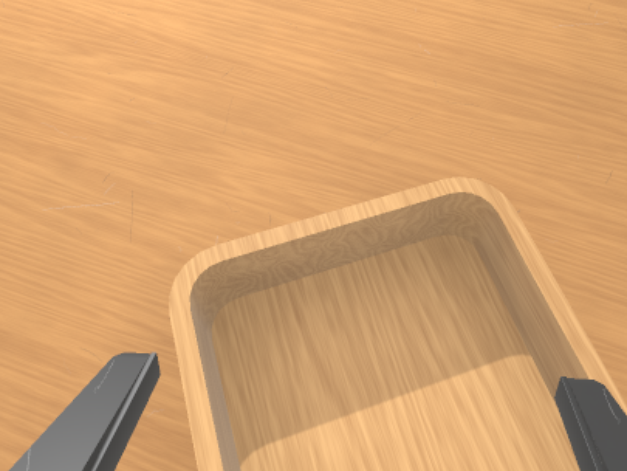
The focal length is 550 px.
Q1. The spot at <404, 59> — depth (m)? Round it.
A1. 0.3 m

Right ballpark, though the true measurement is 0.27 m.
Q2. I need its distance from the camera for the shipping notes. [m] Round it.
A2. 0.27 m

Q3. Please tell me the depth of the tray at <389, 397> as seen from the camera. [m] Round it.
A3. 0.19 m

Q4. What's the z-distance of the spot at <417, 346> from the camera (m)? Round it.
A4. 0.2 m

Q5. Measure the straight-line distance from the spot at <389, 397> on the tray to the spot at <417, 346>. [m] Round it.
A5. 0.02 m

